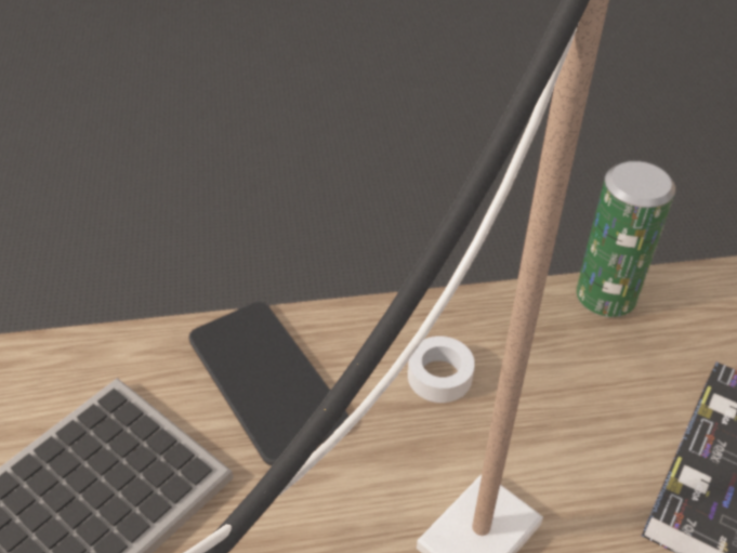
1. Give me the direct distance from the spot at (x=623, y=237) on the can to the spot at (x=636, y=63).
176.4 cm.
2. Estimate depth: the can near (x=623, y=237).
65.4 cm.
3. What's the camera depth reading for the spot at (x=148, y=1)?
247.2 cm.
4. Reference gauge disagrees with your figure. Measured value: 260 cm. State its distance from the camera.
260 cm.
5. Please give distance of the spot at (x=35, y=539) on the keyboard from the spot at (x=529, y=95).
48.3 cm.
